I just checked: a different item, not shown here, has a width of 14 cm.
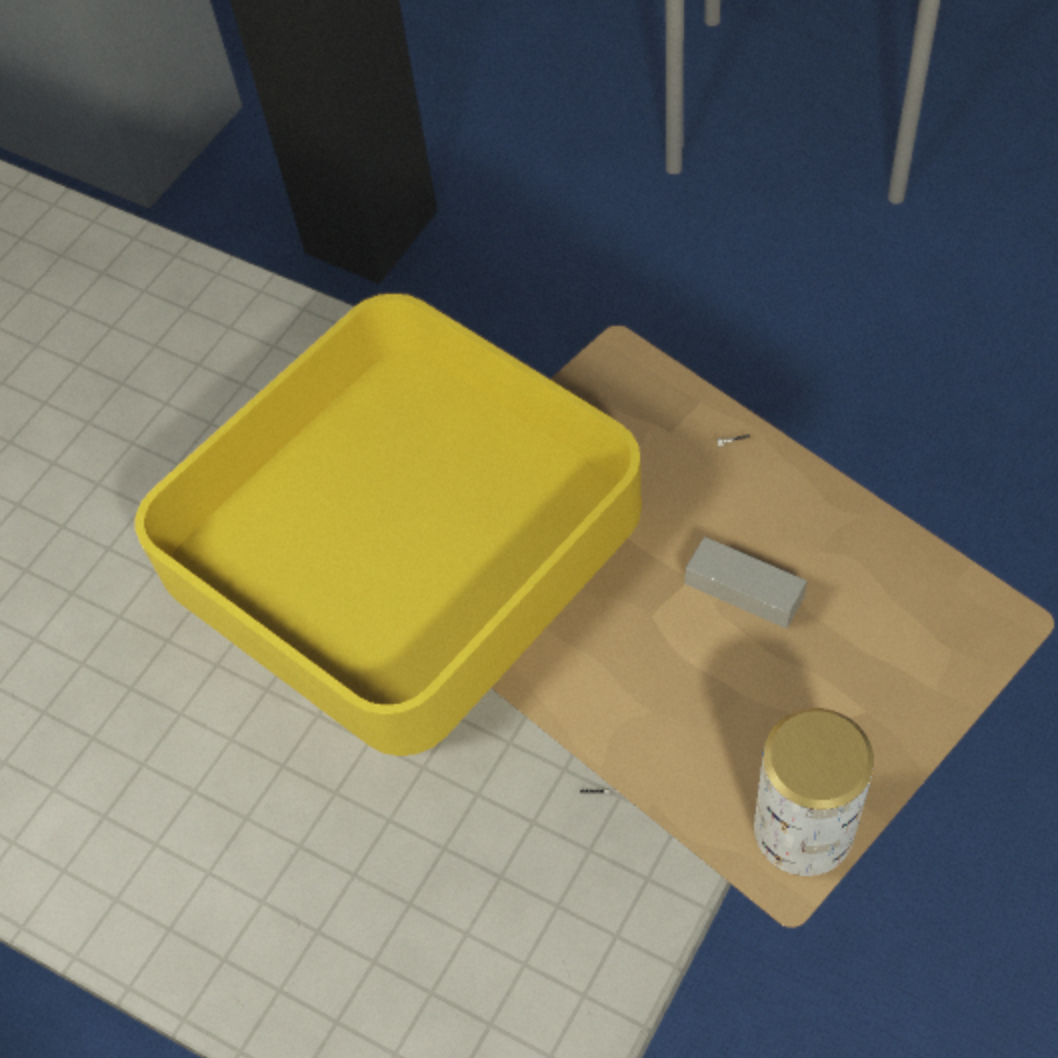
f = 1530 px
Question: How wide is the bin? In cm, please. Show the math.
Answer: Distance from the camera: about 110.5 cm
Edges: (264, 389), (536, 637)
Apparent size = sqrt((536 - 264)^2 + (637 - 389)^2) = 368 px
Actual size = distance from the camera * apparent size / focal length = 110.5 * 368 / 1530 = 26.6 cm
